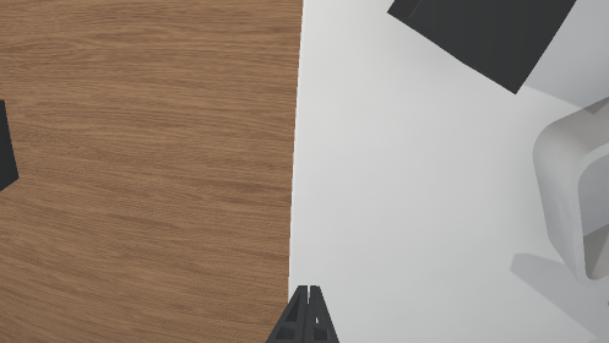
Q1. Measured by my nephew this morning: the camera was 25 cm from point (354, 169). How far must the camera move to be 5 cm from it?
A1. 20 cm

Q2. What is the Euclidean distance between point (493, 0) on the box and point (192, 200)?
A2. 111 cm

